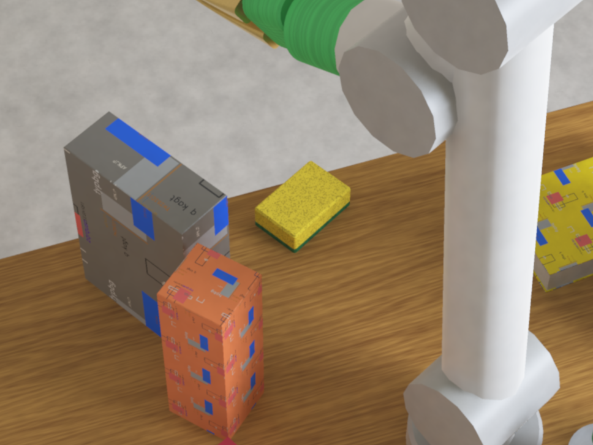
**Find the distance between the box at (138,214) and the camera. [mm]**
1519

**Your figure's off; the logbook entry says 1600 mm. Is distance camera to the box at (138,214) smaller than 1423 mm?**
no

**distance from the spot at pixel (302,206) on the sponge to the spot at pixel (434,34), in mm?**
634

